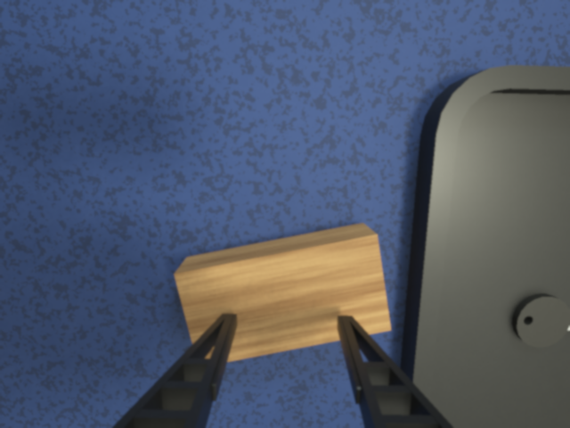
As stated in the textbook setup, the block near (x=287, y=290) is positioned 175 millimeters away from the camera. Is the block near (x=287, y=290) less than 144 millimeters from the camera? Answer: no
